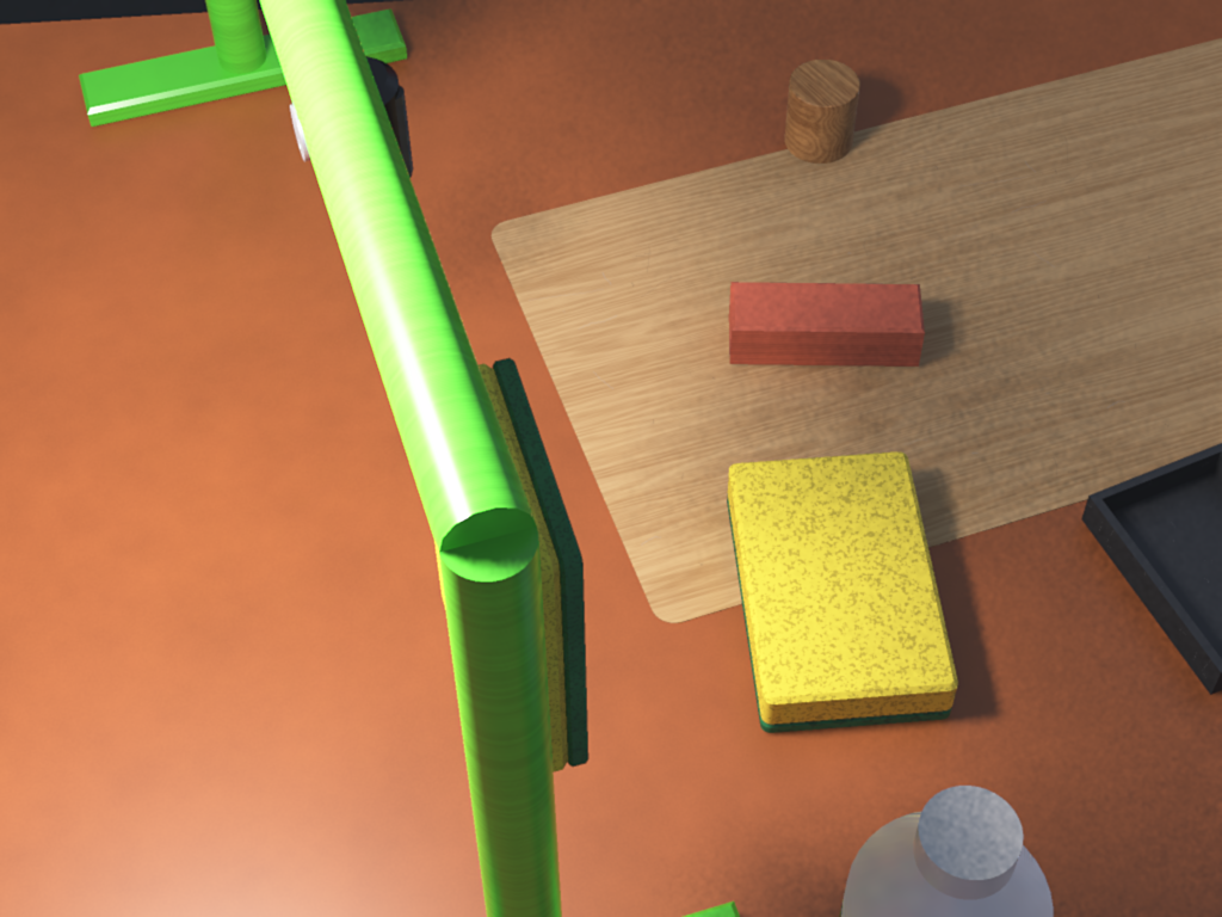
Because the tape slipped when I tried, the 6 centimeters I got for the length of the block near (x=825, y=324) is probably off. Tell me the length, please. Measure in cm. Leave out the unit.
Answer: 8.4
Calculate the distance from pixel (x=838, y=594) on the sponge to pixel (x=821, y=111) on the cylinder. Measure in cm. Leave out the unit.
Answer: 26.5
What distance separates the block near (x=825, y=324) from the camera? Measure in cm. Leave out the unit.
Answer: 86
